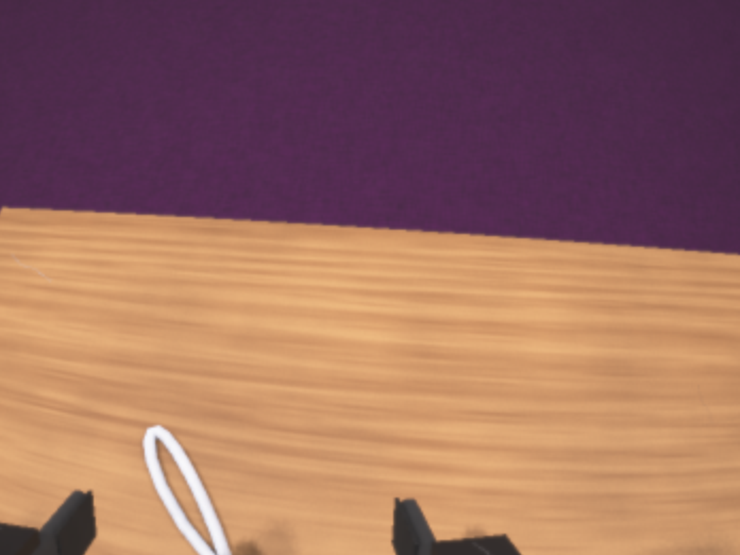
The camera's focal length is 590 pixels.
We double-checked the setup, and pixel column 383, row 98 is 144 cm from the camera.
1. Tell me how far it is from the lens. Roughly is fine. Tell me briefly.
Along the camera's viewing axis, pixel column 383, row 98 is 144 cm out.
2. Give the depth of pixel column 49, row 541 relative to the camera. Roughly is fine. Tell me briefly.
The camera sees pixel column 49, row 541 at a depth of 9 cm.
